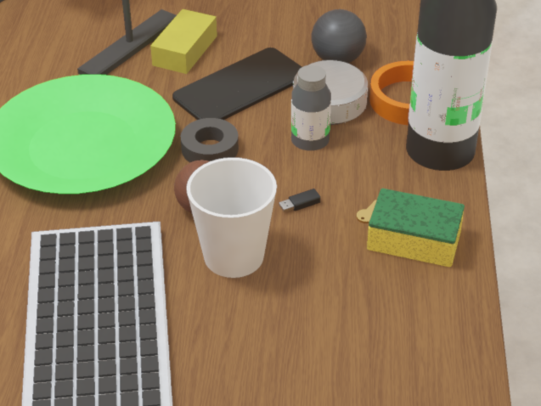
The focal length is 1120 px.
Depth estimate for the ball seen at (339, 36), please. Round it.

132 centimetres

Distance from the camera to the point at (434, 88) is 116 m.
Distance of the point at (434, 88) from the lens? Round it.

That 116 m doesn't fit this picture. I'd estimate 116 centimetres.

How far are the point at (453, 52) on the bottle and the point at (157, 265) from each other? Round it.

36 centimetres

